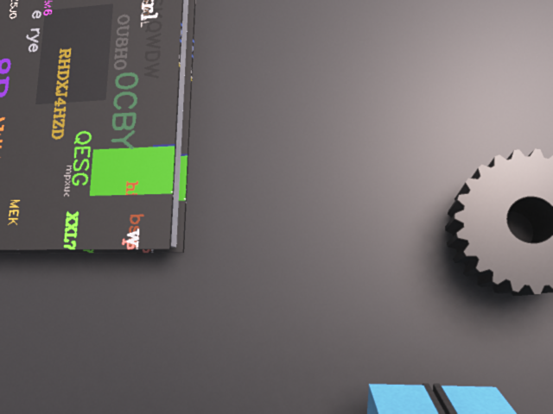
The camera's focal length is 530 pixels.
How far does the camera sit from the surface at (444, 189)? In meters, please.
0.139 metres.

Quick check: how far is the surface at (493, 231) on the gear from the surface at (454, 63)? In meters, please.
0.053 metres.

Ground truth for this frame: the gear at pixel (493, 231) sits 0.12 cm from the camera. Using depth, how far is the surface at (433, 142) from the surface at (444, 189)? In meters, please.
0.013 metres.

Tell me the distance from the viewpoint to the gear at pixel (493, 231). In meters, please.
It looks closer to 0.116 metres, so I'd double-check that 0.12 cm.

